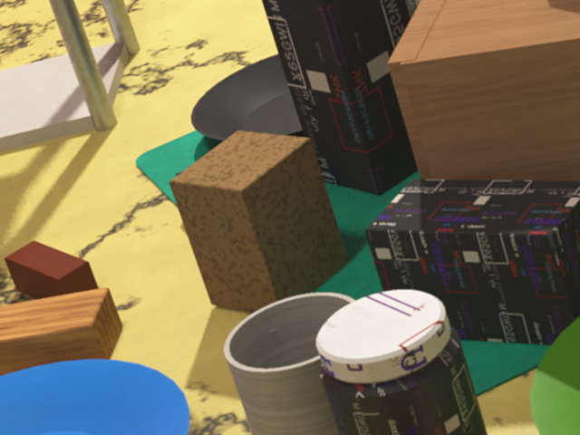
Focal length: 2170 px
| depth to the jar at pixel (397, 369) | 1070 mm. |
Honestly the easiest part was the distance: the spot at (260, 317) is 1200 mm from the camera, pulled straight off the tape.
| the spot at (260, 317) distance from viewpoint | 1200 mm. |
